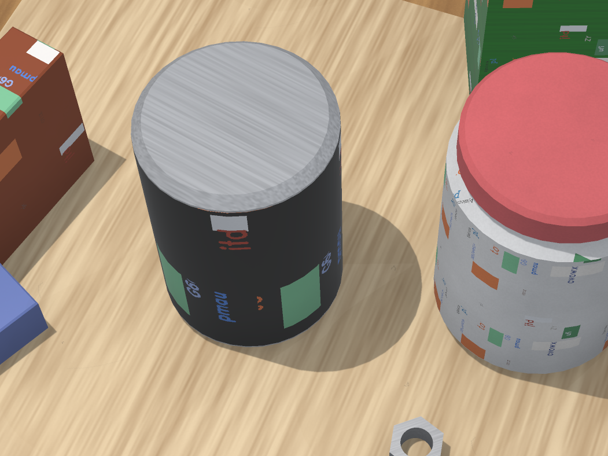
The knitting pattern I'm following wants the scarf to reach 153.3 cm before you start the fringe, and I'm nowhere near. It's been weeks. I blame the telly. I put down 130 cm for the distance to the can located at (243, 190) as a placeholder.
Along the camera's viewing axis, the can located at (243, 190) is 45.2 cm out.
